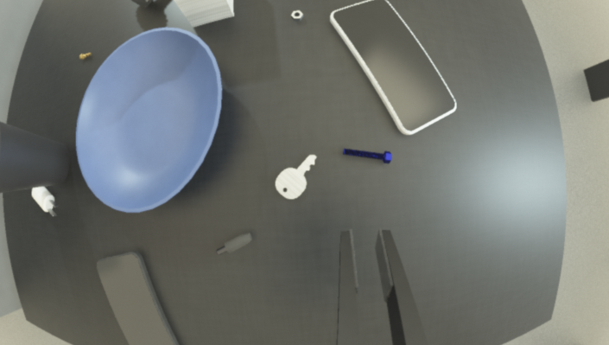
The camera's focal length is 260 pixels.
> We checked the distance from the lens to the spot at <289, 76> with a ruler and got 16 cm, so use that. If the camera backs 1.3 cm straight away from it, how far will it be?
That would be 17.3 cm.
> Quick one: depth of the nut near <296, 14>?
16.2 cm from the camera.
